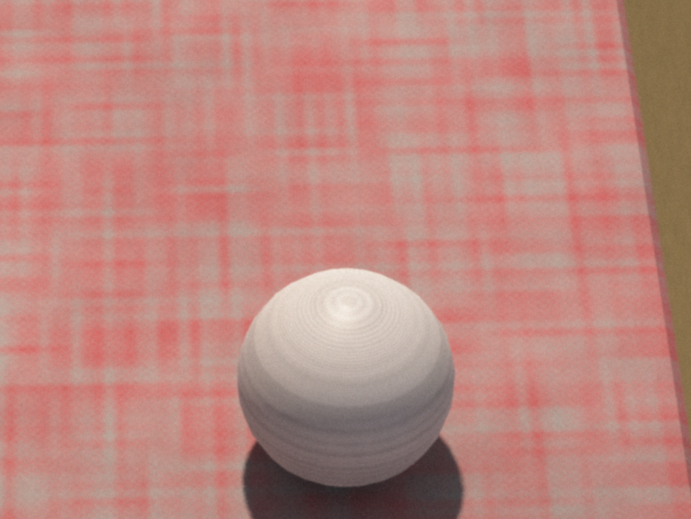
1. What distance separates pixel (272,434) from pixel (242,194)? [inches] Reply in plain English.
Measured in 3D, the distance from pixel (272,434) to pixel (242,194) is 3.6 inches.
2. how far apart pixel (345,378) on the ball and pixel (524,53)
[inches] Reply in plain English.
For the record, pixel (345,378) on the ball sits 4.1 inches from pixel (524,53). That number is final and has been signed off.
Between pixel (345,378) on the ball and pixel (524,53), the distance is 4.1 inches.
